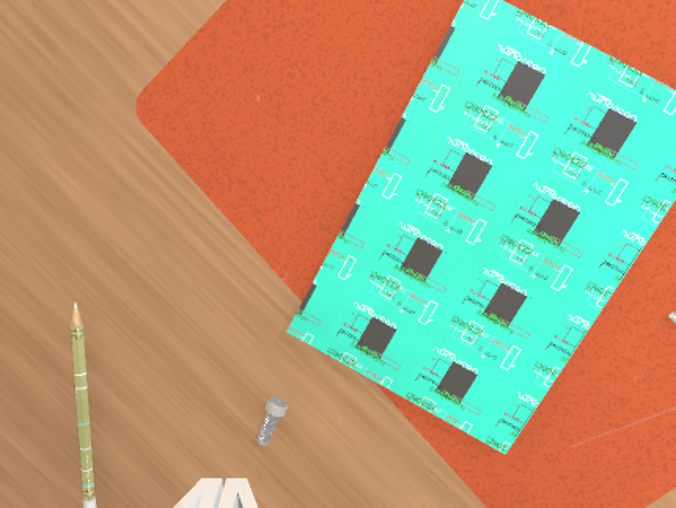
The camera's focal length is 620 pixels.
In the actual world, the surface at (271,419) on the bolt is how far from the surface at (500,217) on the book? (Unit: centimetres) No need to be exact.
Approximately 17 centimeters
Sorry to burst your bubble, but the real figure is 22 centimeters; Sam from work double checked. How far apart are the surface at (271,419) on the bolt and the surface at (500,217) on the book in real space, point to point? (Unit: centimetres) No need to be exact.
22 centimeters
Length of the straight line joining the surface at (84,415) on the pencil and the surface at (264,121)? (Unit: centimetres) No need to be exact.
Approximately 27 centimeters
